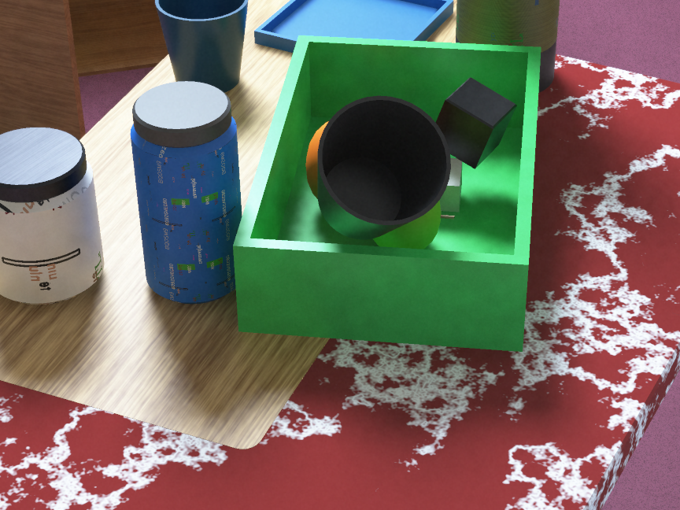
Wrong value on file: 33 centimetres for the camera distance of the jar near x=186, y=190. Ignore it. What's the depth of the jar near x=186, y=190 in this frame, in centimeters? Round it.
109

